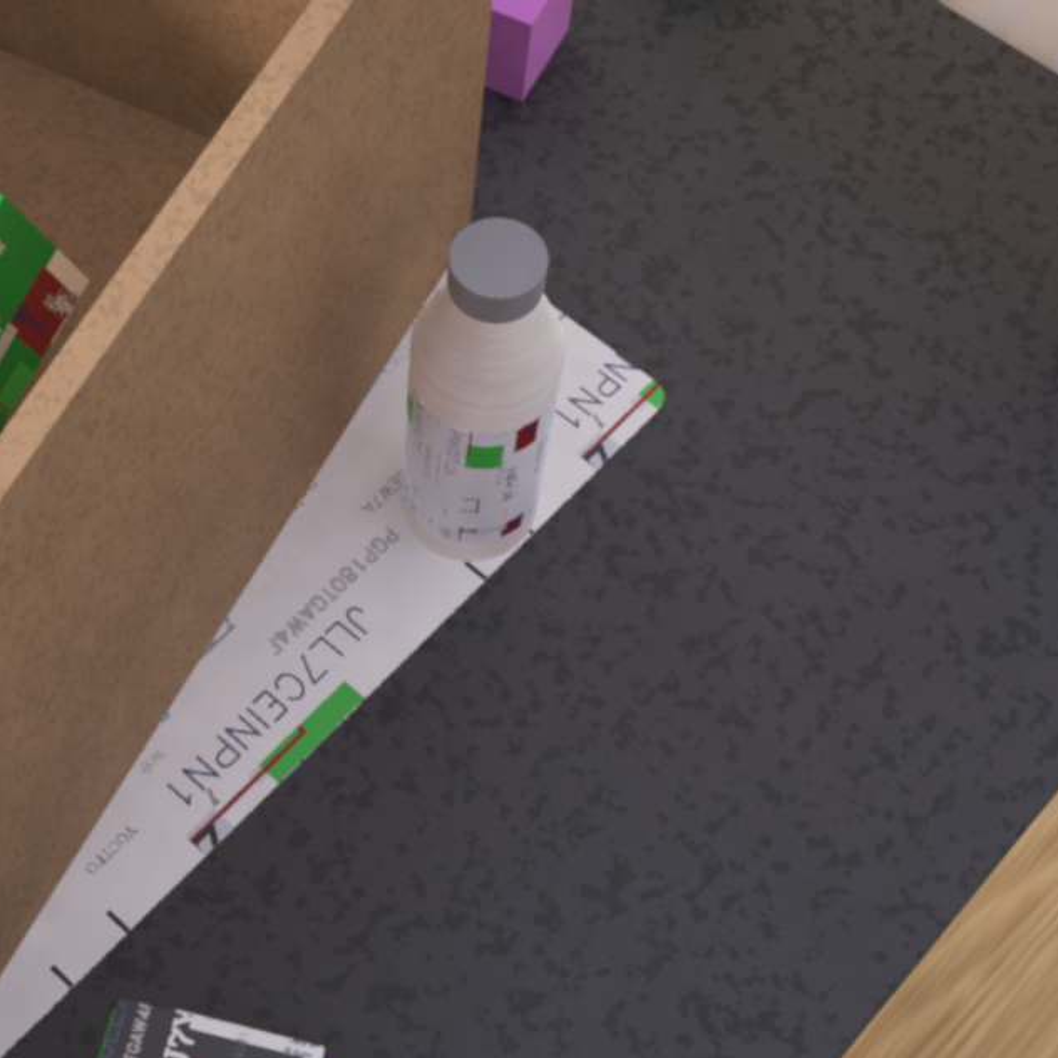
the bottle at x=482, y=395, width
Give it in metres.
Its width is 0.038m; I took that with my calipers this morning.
0.038

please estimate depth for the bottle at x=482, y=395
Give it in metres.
0.479

